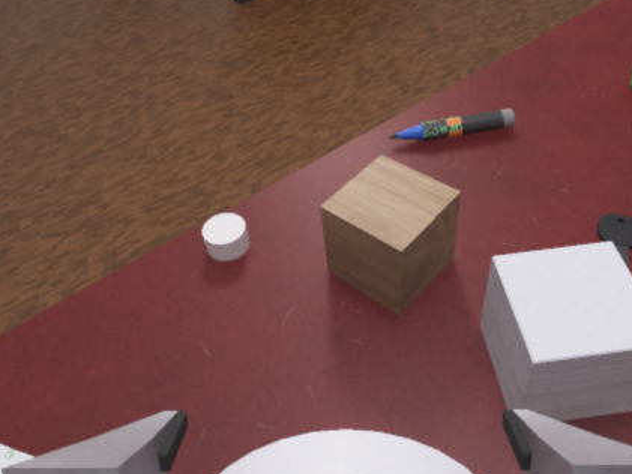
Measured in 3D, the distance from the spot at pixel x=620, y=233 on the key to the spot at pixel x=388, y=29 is 201 cm.
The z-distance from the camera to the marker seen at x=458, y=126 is 41 cm.
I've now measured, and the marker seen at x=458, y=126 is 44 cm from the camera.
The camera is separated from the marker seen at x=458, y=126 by 44 cm.
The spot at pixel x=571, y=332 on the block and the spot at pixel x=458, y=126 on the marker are 22 cm apart.
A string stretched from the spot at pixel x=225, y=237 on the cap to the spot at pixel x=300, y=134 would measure 159 cm.
